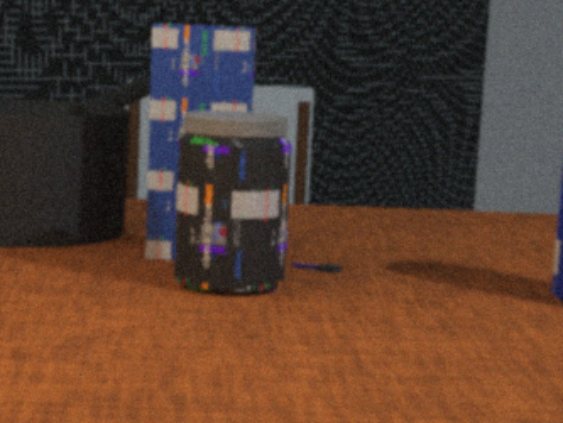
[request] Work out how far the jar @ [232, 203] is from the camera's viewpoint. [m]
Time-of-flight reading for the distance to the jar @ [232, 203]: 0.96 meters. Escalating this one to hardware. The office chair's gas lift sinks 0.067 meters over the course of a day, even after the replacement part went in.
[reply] 0.96
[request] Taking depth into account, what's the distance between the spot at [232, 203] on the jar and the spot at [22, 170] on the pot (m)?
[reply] 0.25
